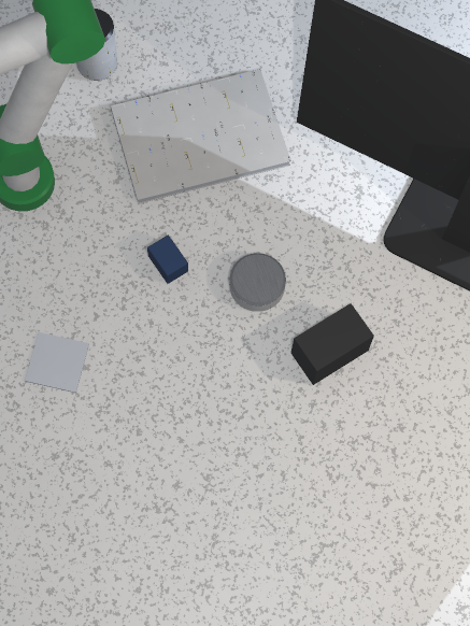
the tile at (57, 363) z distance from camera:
2.18 m
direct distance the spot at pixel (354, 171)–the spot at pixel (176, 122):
0.29 m
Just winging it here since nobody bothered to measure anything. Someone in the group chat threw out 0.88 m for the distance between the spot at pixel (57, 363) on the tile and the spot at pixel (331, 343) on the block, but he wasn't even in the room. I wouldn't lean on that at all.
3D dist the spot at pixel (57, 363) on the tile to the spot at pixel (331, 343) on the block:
0.41 m
